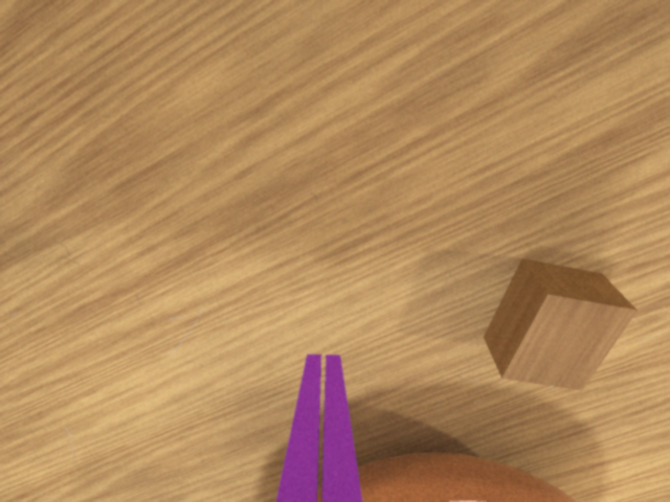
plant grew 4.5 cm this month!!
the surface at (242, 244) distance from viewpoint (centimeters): 14.8
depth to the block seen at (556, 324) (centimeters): 14
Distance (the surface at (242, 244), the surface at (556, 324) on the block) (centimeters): 10.2
